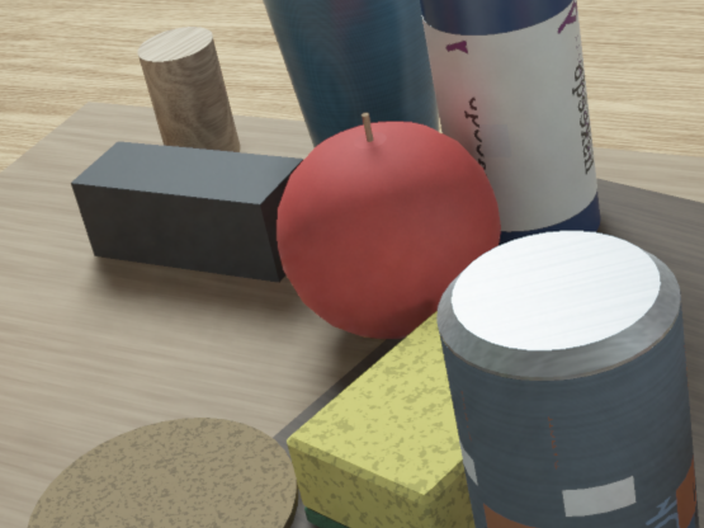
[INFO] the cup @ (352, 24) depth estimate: 23.1 inches
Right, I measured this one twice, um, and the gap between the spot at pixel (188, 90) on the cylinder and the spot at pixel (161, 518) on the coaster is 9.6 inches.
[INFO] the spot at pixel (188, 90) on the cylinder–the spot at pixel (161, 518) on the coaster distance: 9.6 inches
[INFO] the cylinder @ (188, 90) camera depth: 26.4 inches
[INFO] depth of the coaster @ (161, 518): 19.2 inches
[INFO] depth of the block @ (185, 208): 23.7 inches
